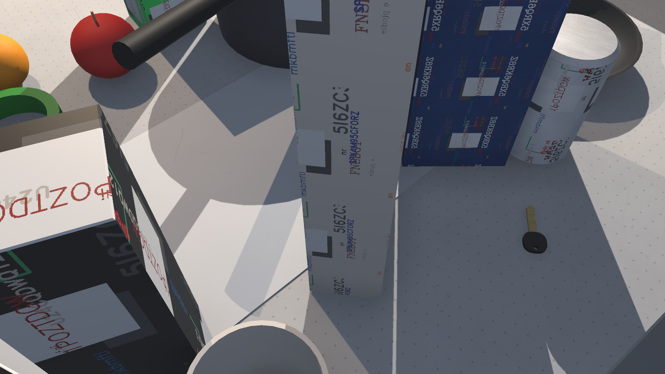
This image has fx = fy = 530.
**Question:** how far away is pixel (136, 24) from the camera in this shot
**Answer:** 62.3 centimetres

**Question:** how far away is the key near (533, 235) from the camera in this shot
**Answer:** 44.1 centimetres

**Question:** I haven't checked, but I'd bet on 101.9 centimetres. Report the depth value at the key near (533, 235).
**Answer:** 44.1 centimetres

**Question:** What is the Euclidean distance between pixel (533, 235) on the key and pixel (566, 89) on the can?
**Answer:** 12.1 centimetres

